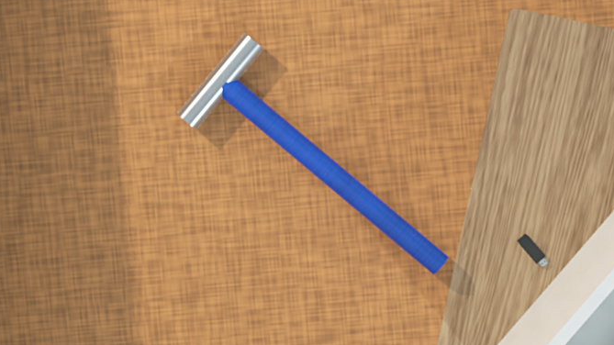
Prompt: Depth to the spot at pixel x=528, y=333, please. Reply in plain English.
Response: The distance from the camera to the spot at pixel x=528, y=333 is 158 centimeters.

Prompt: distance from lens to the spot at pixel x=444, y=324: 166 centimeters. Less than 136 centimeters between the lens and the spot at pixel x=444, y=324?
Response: nope

